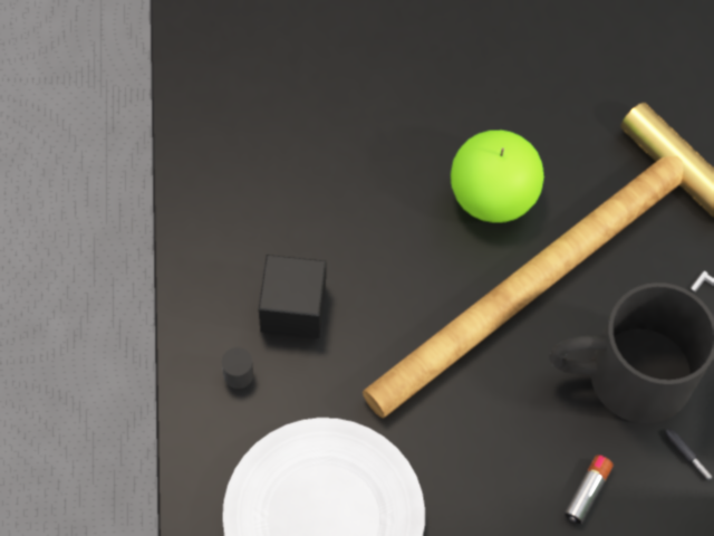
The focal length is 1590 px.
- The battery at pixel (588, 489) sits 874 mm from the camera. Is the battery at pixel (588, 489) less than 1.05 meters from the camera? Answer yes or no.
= yes
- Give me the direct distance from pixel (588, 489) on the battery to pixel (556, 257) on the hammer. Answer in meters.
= 0.138
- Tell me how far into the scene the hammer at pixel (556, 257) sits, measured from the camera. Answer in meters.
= 0.924
